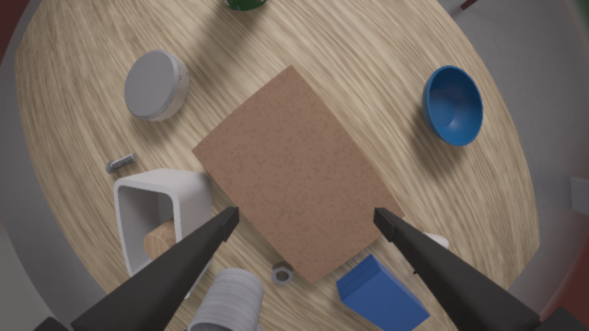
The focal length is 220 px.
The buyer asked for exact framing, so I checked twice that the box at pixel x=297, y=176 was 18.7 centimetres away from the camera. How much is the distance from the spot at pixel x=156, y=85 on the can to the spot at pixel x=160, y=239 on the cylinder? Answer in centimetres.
15.2

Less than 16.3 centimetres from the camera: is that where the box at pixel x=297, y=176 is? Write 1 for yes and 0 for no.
0

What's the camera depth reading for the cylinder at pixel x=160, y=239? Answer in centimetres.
16.4

